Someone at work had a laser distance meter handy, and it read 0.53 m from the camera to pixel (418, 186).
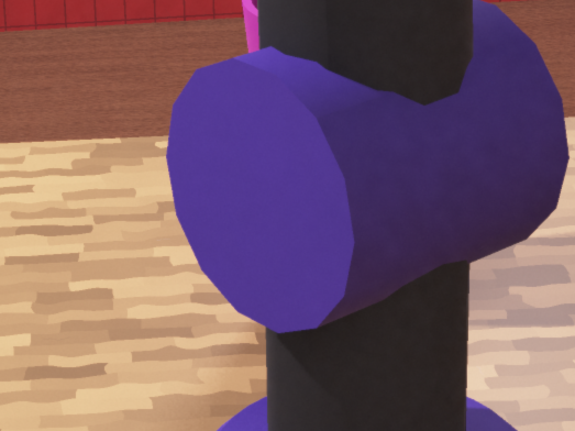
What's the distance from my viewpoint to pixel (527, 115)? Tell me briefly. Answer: Depth: 0.553 m.
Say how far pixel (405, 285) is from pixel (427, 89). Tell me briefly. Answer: I get 0.054 m.
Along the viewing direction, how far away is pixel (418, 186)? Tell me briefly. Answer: The answer is 0.53 m.
